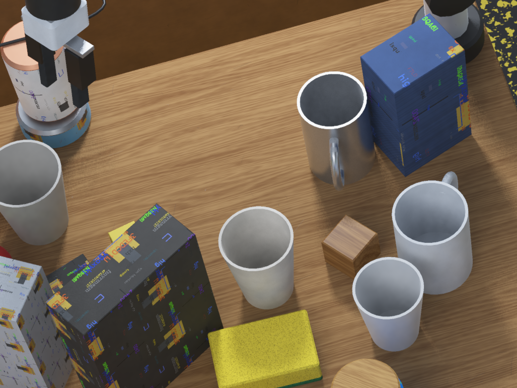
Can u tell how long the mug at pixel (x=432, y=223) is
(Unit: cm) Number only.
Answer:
13
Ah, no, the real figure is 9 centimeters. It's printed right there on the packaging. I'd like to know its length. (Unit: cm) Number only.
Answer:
9
